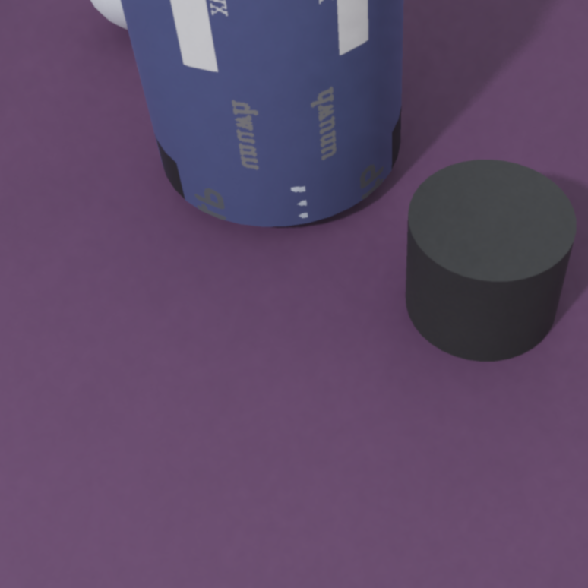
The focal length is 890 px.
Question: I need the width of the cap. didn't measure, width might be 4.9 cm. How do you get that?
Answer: Depth ≈ 20.1 cm
Edge pixels: (407, 240), (564, 279)
Size in the image = sqrt((564 - 407)^2 + (279 - 240)^2) = 162 px
True size = depth * size in the image / focal length = 20.1 * 162 / 890 = 3.7 cm
